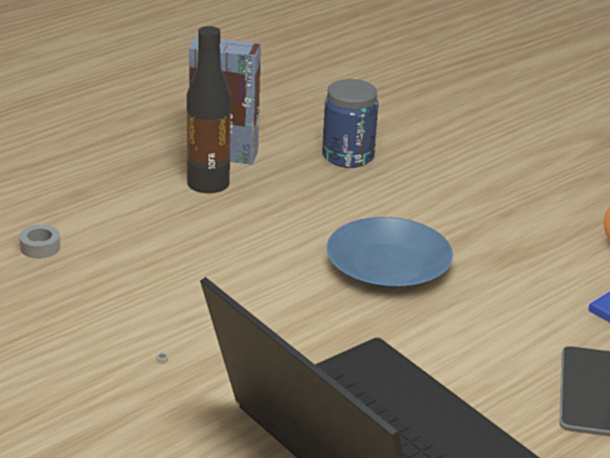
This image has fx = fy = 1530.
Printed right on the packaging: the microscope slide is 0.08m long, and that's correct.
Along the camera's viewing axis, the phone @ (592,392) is 1.75m out.
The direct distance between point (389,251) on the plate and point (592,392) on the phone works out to 0.36m.
